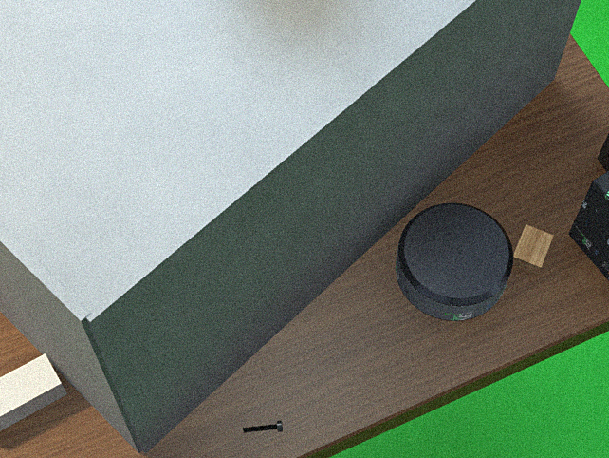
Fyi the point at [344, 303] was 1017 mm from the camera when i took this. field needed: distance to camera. 1017 mm.
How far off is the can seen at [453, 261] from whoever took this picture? ~989 mm.
